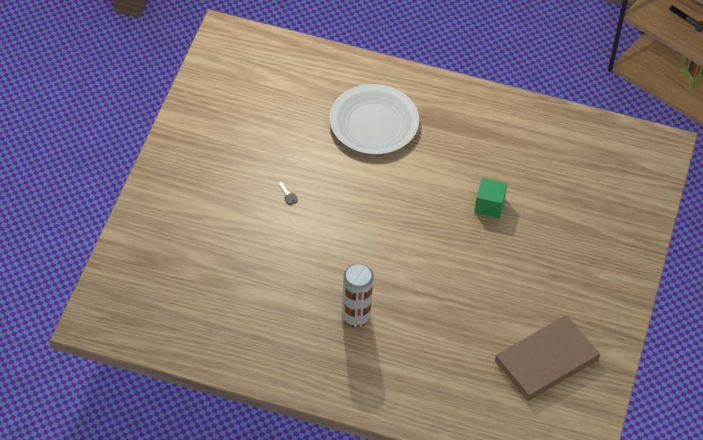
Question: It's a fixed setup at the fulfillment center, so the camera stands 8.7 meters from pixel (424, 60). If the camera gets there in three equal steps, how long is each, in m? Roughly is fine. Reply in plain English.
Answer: Going by the figure you gave, it's 2.9 meters.

